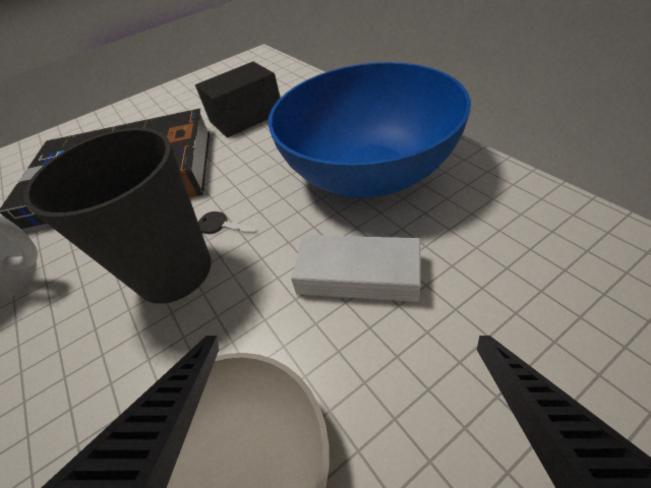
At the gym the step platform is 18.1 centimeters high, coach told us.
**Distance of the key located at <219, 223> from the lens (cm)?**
about 32.5 centimeters

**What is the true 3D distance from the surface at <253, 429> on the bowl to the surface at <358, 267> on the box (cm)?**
about 11.5 centimeters

